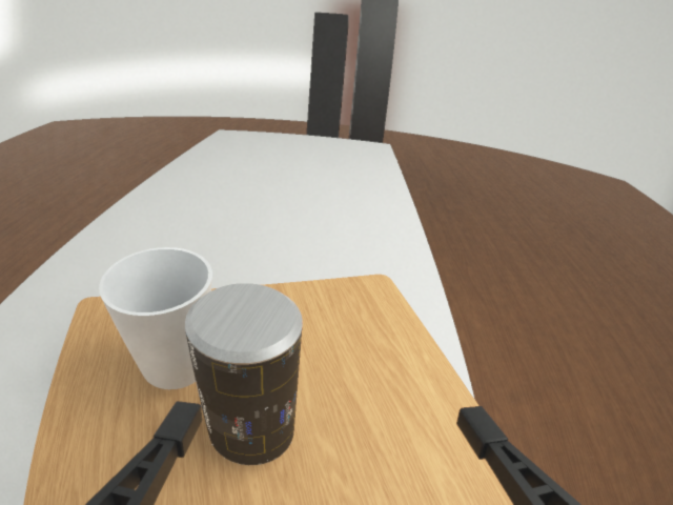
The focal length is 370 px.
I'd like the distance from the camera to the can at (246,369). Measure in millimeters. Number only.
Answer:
175
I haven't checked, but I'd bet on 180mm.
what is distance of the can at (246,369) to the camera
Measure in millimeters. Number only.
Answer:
175
